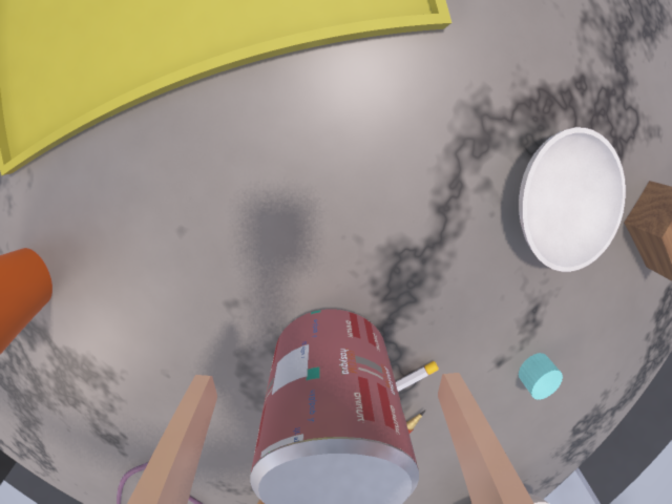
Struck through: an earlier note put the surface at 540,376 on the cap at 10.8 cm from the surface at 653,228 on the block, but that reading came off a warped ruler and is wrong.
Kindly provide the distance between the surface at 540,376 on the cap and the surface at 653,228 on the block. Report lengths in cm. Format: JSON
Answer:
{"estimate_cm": 14.1}
